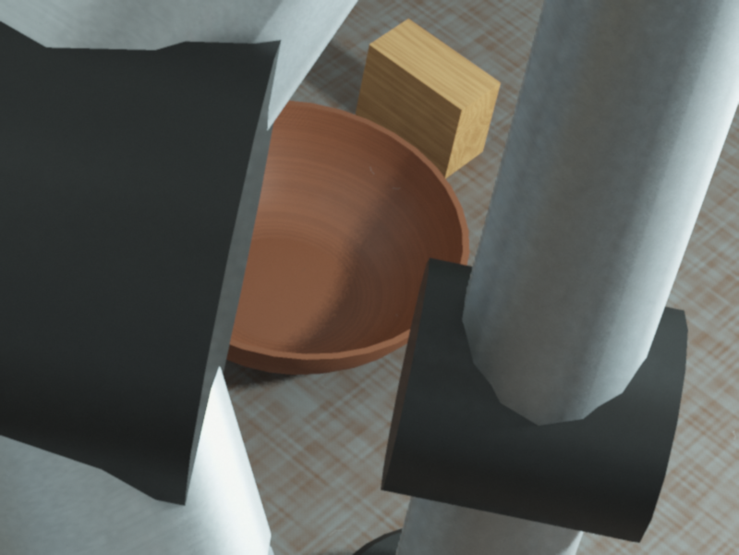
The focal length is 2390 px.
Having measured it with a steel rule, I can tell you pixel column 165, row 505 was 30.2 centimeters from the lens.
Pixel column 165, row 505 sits 30.2 centimeters from the camera.
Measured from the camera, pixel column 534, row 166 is 54.8 centimeters away.
